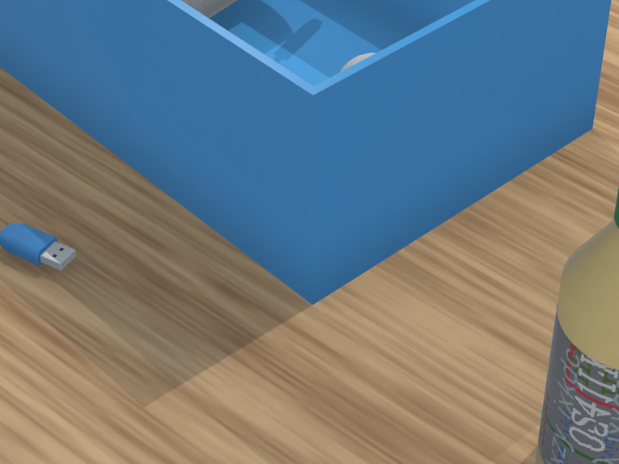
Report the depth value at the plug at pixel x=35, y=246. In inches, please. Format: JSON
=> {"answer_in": 29.4}
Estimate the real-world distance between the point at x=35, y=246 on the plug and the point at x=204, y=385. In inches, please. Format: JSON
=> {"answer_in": 4.6}
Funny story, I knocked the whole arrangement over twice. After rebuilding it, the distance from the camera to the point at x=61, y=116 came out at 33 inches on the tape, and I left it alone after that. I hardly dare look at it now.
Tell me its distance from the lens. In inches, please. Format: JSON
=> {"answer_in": 33}
